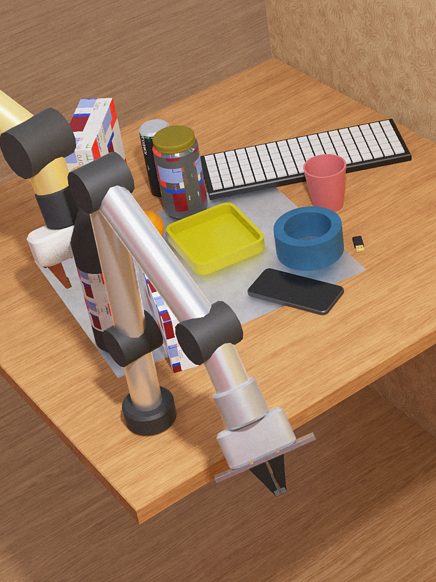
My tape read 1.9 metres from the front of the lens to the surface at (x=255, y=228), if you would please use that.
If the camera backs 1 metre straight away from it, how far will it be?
It works out to 2.9 metres.
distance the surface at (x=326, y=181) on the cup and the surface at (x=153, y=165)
It comes to 0.28 metres.
